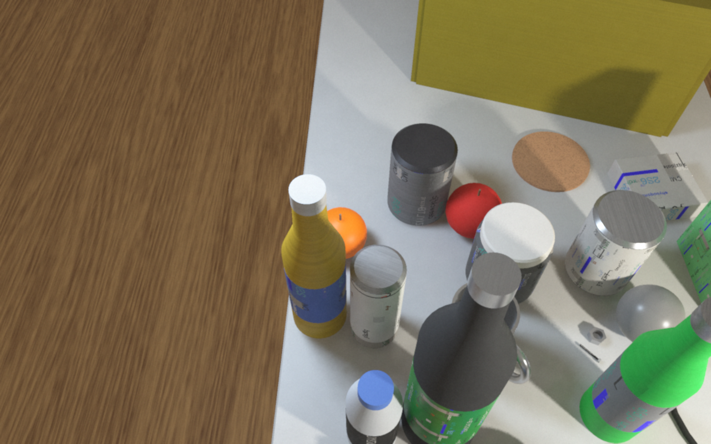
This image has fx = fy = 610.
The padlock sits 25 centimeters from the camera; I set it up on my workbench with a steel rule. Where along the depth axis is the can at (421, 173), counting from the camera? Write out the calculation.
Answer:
True size ≈ 7.1 cm
Edge pixels: (389, 171), (452, 176)
Size in pixels = √((452 − 389)² + (176 − 171)²) = 63 px
Depth = focal length × true size / size in pixels = 610 × 7.1 / 63 = 68.7 cm
